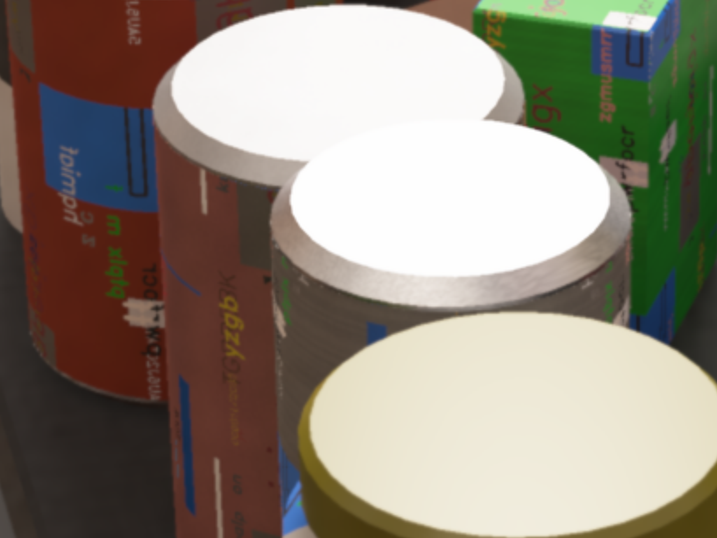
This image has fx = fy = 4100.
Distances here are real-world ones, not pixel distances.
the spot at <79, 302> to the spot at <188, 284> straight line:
10 cm
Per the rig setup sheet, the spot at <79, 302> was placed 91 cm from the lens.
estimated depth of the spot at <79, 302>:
91 cm
